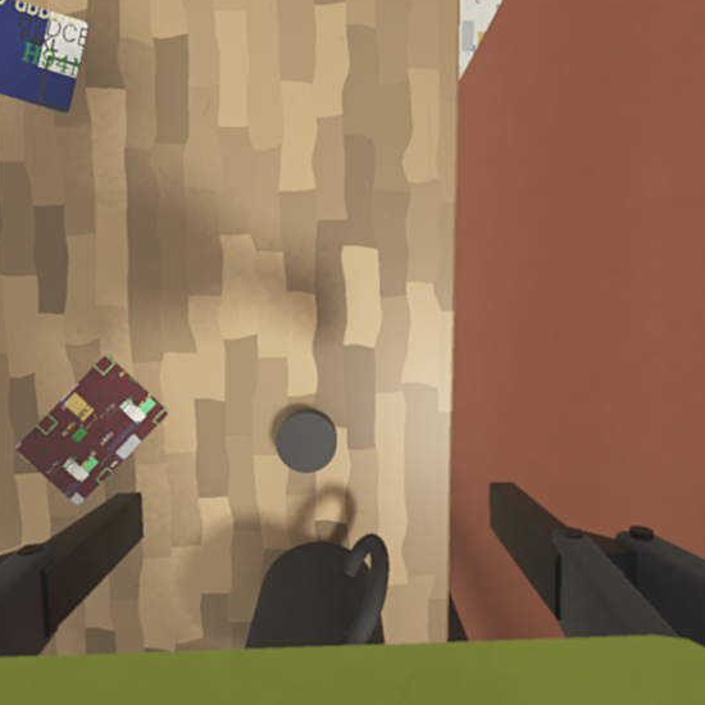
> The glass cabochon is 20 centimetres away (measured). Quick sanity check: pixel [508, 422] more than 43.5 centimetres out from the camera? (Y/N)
Y.
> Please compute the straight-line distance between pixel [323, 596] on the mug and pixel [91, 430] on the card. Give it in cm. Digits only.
17.8
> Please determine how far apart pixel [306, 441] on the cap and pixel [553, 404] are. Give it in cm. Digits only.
31.7
